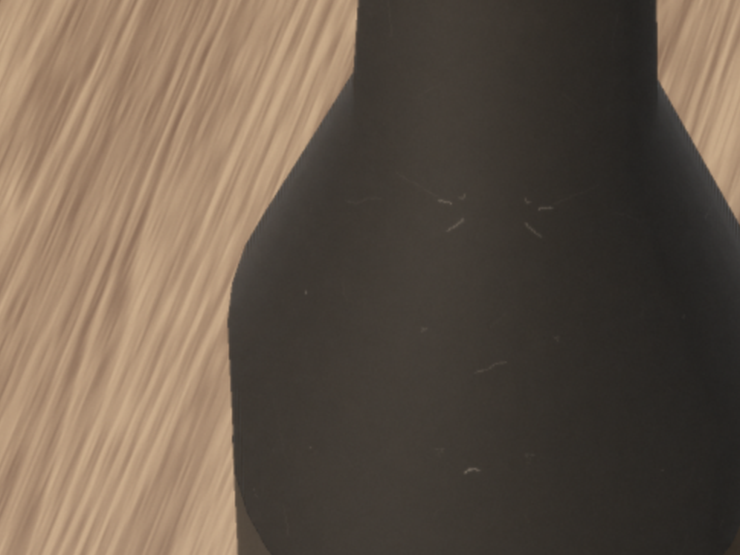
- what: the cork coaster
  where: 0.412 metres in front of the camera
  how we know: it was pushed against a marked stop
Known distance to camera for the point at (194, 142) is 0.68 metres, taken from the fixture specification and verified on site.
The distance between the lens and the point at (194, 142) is 0.68 metres.
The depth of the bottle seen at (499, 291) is 0.477 metres.
